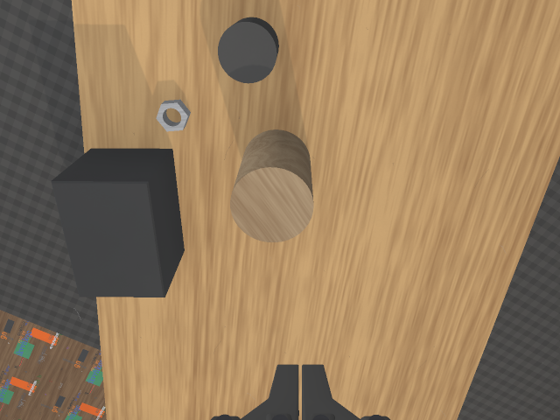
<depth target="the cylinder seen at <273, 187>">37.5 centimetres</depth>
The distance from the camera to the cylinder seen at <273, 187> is 37.5 centimetres.
